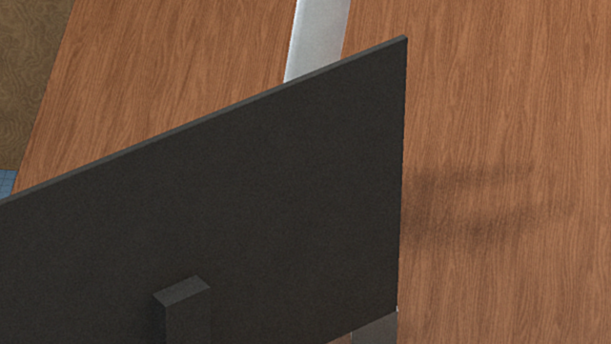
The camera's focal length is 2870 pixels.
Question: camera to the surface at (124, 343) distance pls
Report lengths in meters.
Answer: 2.94 metres

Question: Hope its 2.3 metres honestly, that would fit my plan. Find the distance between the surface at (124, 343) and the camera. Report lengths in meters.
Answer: 2.94 metres

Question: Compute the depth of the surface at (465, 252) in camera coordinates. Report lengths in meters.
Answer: 3.44 metres

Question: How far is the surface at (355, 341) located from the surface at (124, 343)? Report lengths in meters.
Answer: 0.43 metres

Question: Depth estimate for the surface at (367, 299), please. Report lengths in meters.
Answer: 3.15 metres

